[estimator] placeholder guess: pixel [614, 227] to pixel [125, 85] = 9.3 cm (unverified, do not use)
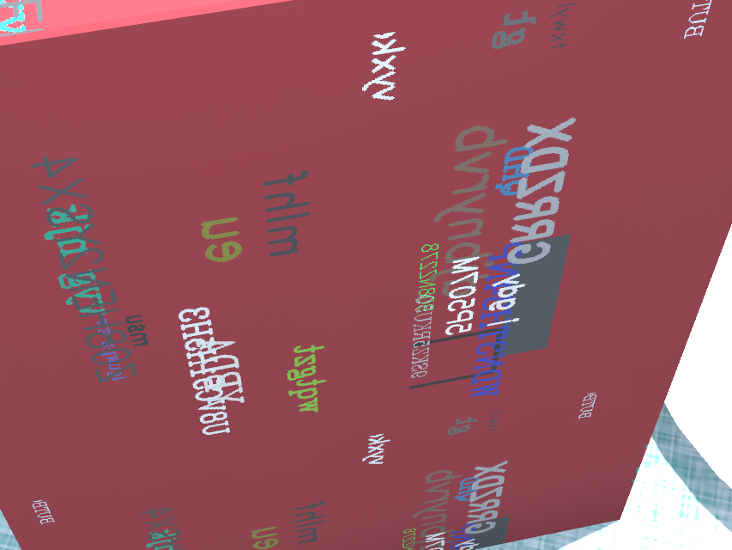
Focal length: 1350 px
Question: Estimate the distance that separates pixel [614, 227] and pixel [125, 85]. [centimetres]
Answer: approx. 10.1 cm

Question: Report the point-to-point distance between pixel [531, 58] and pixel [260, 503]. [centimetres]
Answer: approx. 14.6 cm

